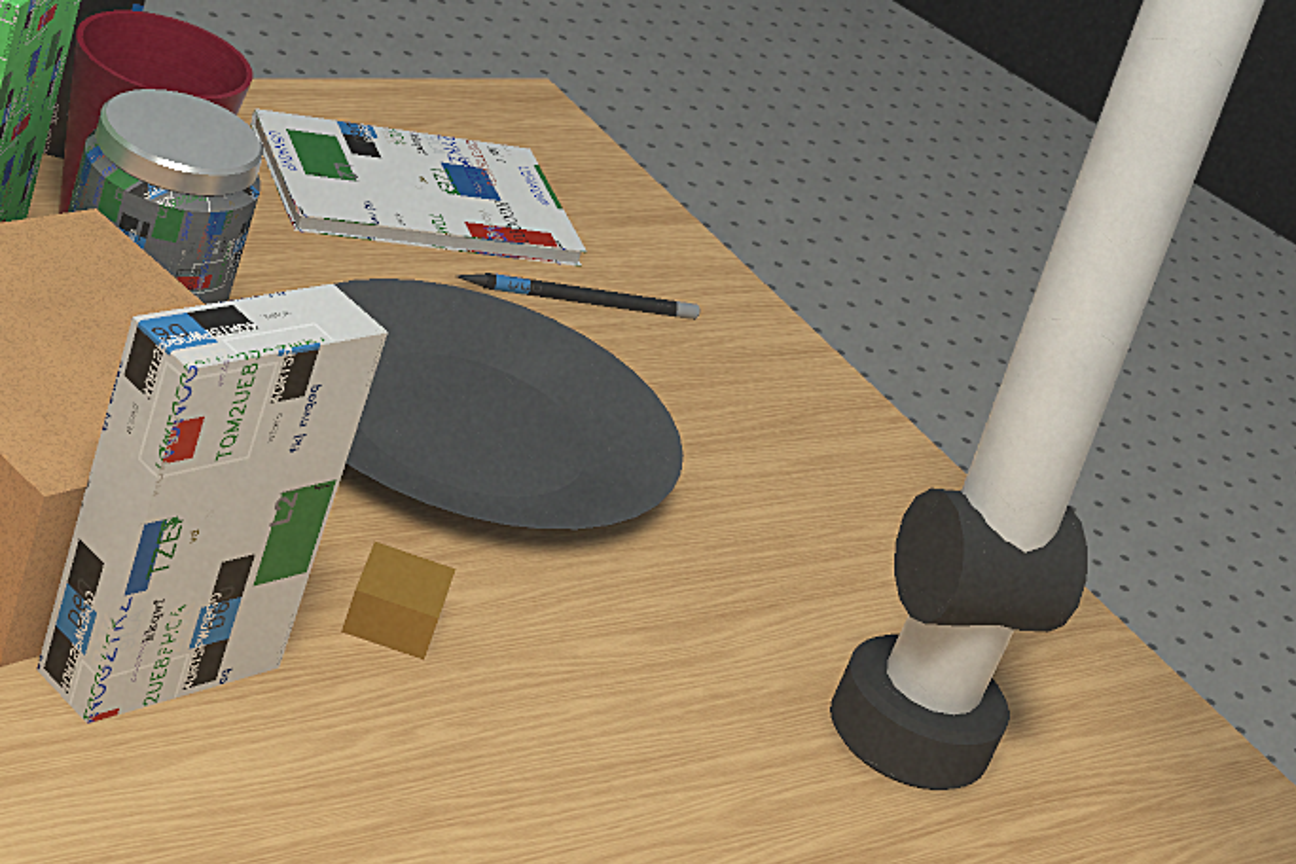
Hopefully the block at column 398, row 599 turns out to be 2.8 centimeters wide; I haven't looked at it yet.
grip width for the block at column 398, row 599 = 3.8 centimeters.
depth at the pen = 157.6 centimeters.
